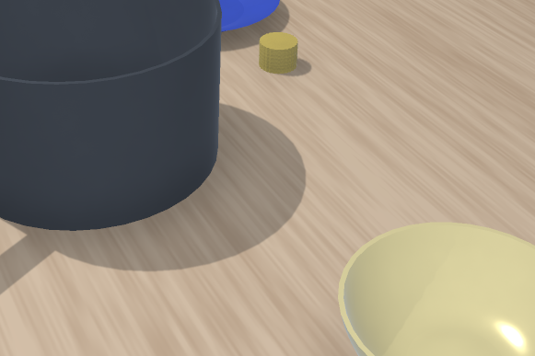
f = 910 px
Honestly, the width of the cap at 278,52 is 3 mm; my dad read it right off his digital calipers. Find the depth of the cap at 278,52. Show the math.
3 mm can't be right, so I'll go by the picture.
Physical size ≈ 3.3 cm
Edge pixels: (259, 52), (296, 52)
Size in the image = 296 − 259 = 37 px
Distance from the camera = focal length × physical size / size in the image = 910 × 3.3 / 37 = 81.2 cm
